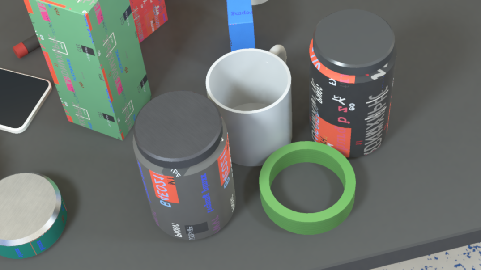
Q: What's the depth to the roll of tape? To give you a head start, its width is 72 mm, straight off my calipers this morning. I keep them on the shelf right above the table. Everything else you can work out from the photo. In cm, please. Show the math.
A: Real size ≈ 7.2 cm (given)
Edge pixels: (259, 187), (355, 187)
Apparent size = 355 - 259 = 96 px
Focal length ≈ 790 px
Depth = focal length * real size / apparent size = 790 * 7.2 / 96 = 59.2 cm
